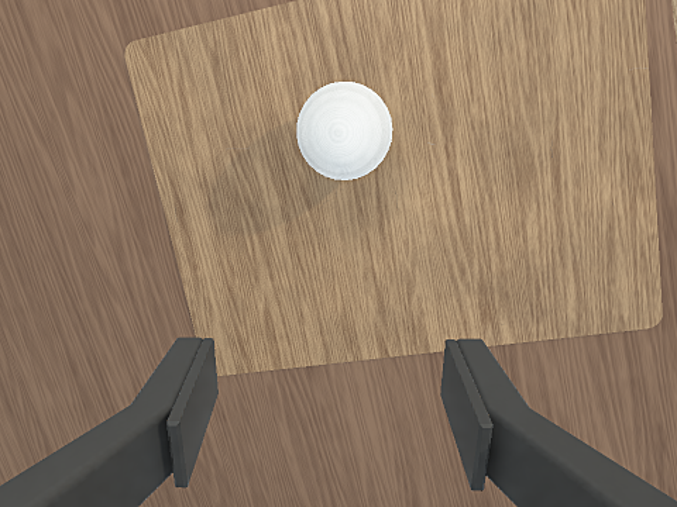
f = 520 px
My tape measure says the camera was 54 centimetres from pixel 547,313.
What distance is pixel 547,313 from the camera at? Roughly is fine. 54 centimetres, going by the figure you gave.
